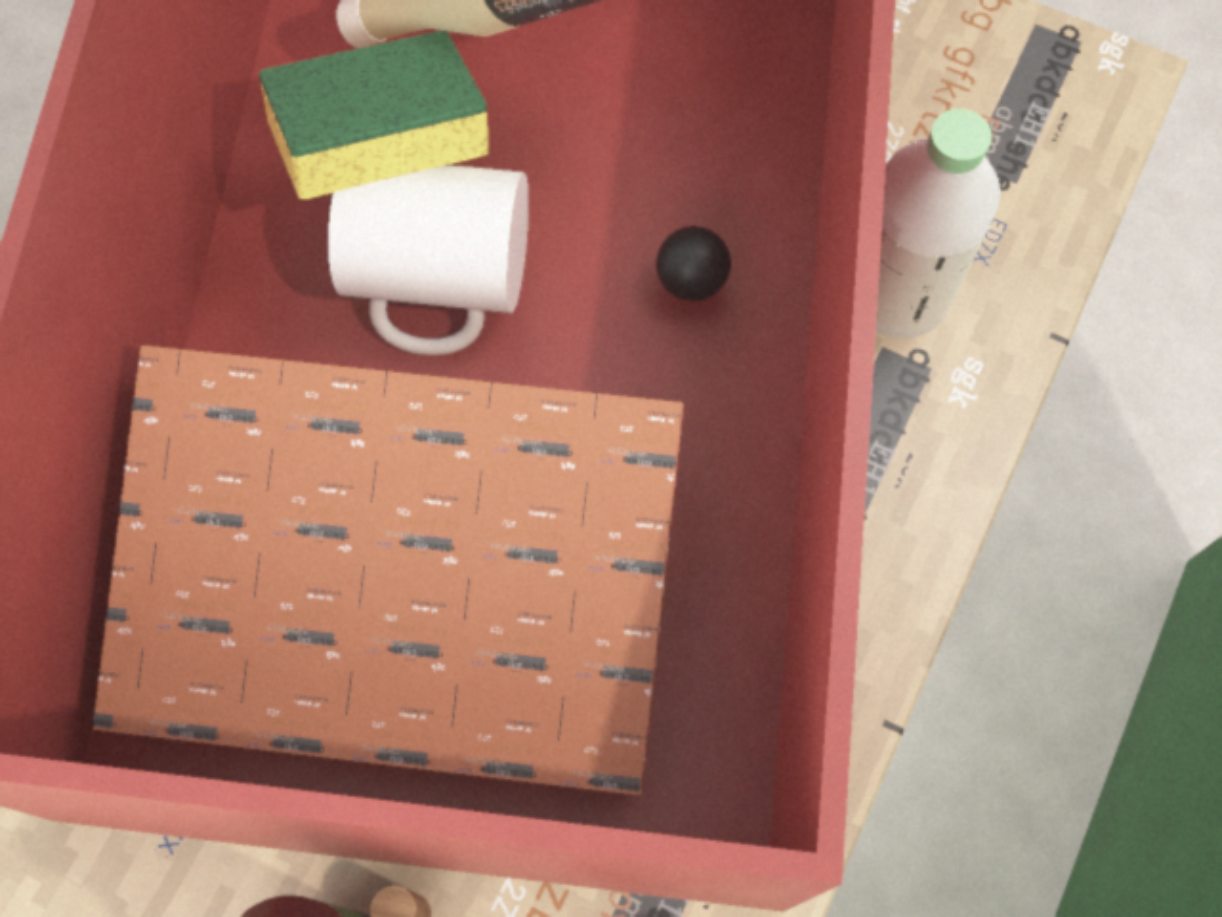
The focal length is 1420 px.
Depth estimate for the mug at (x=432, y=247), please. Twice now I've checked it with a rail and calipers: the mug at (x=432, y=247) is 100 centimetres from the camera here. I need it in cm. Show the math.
Depth = 100.0 cm (as stated)
Answer: 100.0 cm
